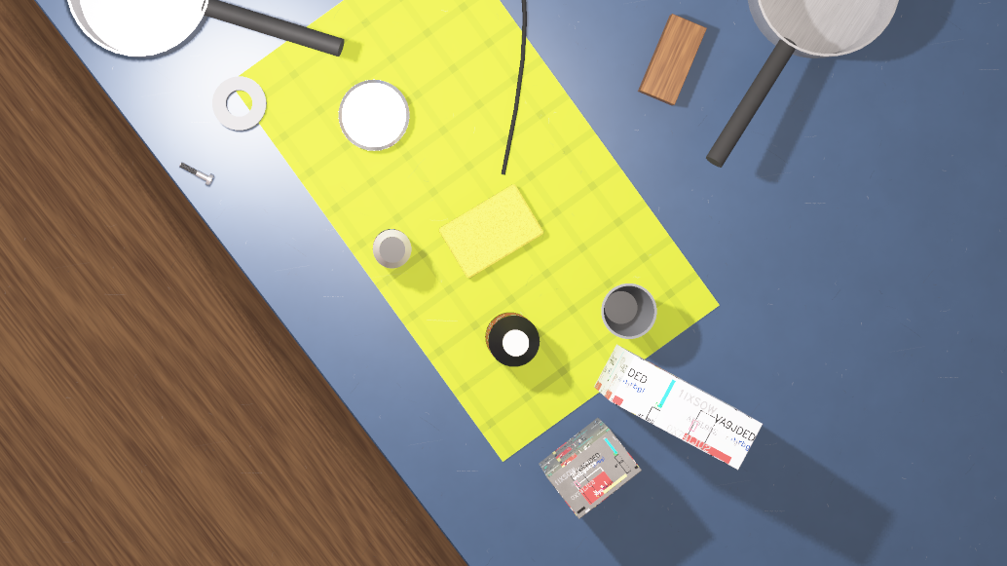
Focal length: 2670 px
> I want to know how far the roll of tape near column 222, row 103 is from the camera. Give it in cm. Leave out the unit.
320
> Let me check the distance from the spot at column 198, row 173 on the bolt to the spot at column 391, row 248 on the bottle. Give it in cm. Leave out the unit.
28
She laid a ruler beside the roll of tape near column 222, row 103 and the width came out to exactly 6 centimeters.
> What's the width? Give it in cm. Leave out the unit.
6
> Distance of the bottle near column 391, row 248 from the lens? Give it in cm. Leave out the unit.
287
